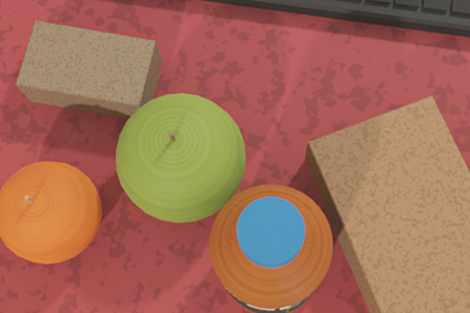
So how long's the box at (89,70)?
The true length of the box at (89,70), not its pixel size, is 3.3 in.
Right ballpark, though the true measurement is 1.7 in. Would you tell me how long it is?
Along its longest axis, the box at (89,70) measures 1.7 in.
